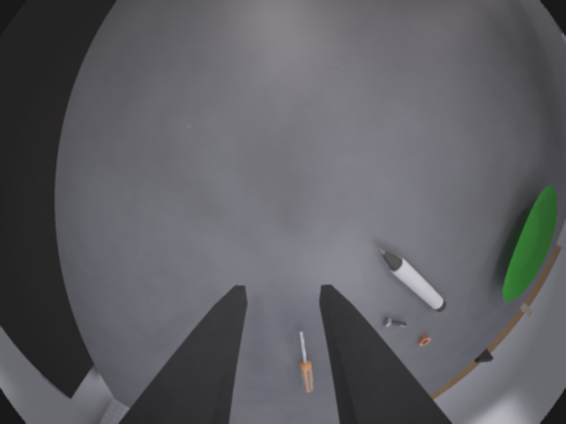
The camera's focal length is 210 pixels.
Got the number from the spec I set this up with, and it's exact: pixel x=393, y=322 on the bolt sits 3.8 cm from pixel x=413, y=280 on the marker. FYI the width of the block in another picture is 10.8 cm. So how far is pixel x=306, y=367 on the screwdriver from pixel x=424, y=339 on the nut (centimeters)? 9.2 cm
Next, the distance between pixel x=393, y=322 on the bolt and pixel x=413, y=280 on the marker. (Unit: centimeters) 3.8 cm
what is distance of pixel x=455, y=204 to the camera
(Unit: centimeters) 8.4 cm
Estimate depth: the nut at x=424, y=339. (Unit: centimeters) 11.1 cm
